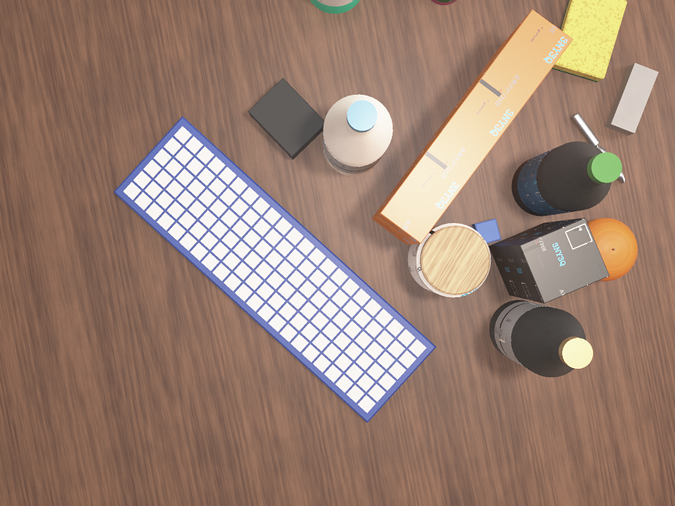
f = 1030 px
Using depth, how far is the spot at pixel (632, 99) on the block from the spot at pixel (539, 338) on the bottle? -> 37.7 centimetres
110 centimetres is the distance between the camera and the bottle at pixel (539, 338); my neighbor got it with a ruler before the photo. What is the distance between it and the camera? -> 110 centimetres
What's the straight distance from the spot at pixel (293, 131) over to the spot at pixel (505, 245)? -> 29.9 centimetres
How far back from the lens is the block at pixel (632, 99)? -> 129.9 centimetres
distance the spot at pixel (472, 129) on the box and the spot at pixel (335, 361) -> 36 centimetres
